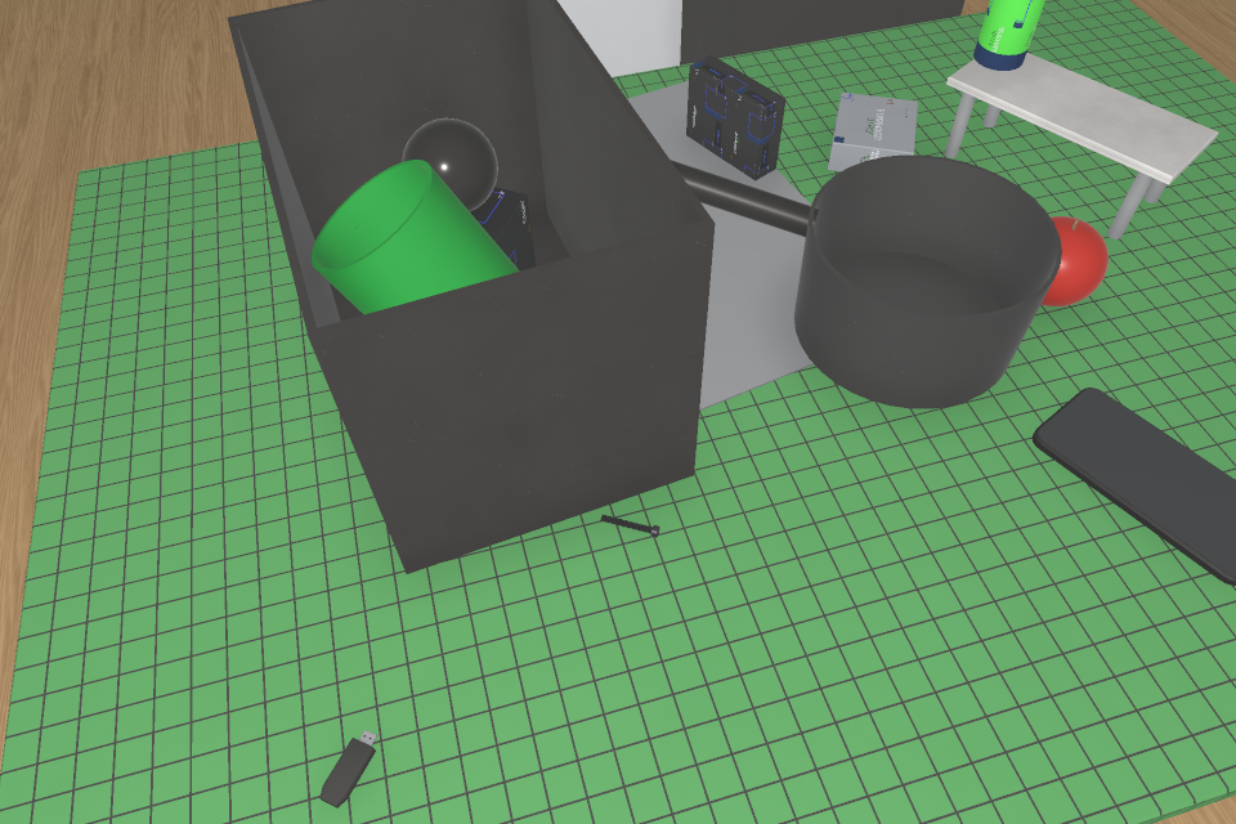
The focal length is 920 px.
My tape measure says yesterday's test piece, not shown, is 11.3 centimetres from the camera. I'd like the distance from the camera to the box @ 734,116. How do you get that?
Actual size ~ 9.7 cm
Opposite edges: (688, 90), (778, 144)
Apparent size = sqrt((778 - 688)**2 + (144 - 90)**2) = 105 px
Depth = focal length * actual size / apparent size = 920 * 9.7 / 105 = 85.0 cm
